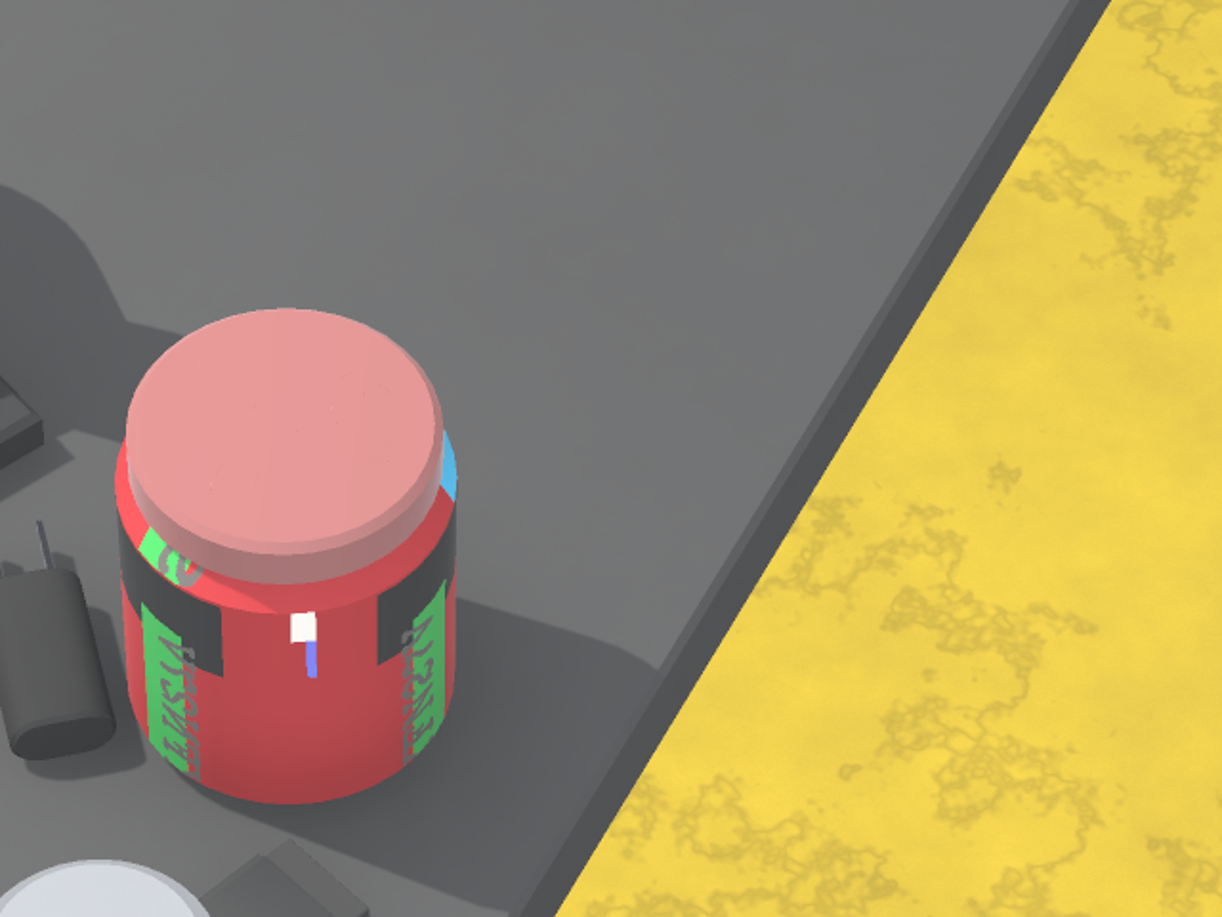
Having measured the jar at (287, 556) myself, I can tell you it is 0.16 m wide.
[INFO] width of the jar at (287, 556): 0.16 m
